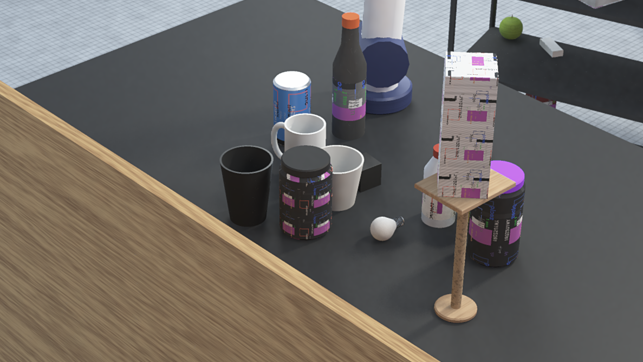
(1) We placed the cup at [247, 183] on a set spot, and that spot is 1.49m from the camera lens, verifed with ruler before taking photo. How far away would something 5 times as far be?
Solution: 7.45m.
